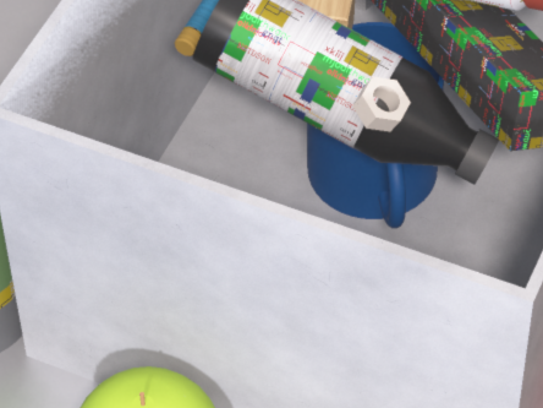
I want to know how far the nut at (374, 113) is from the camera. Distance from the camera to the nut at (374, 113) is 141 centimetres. Depth: 141 centimetres.
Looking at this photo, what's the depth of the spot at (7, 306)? The depth is 150.5 centimetres.
